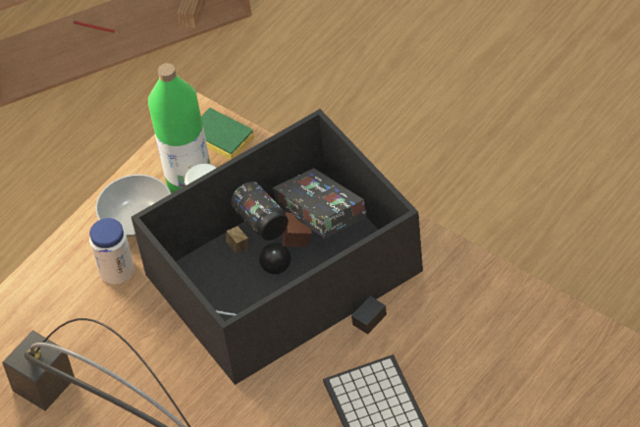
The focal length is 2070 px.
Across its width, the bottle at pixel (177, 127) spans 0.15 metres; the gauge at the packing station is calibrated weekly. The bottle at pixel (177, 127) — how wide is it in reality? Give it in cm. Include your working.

Real span ≈ 15.0 cm (your figure)
No estimate is needed, so the answer is 15.0 cm.
